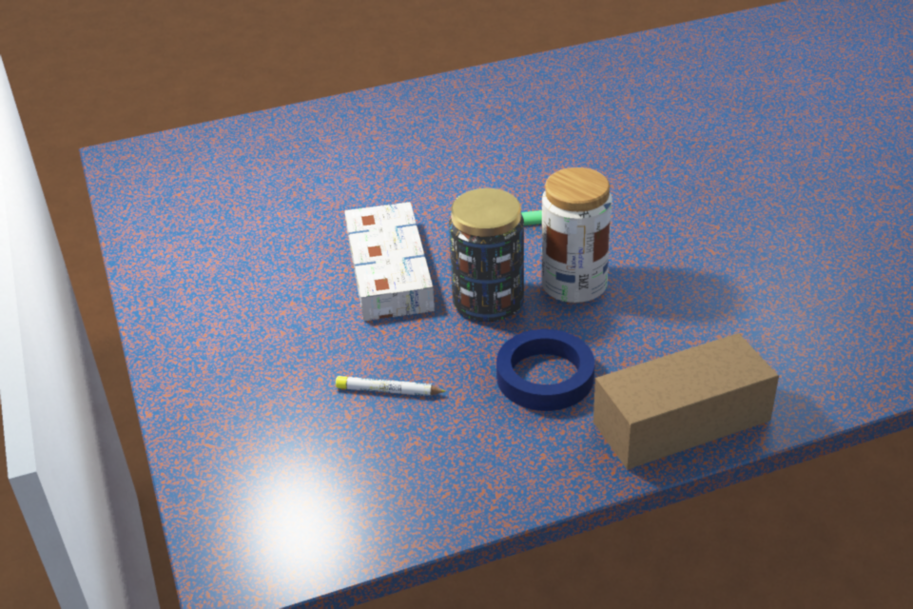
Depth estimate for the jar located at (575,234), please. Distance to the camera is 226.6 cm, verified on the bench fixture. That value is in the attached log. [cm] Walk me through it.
Depth = 226.6 cm (your figure)
So the depth is 226.6 cm.
